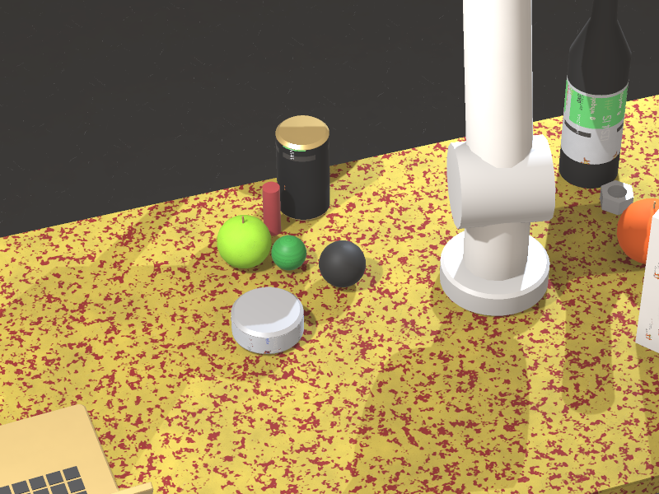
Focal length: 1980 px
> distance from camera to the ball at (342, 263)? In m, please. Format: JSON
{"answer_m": 2.35}
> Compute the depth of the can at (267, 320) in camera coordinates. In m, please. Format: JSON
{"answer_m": 2.29}
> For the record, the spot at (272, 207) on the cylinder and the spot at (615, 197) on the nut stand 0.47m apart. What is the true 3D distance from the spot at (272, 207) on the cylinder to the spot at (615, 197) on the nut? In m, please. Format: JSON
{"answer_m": 0.47}
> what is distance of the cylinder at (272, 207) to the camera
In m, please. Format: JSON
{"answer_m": 2.59}
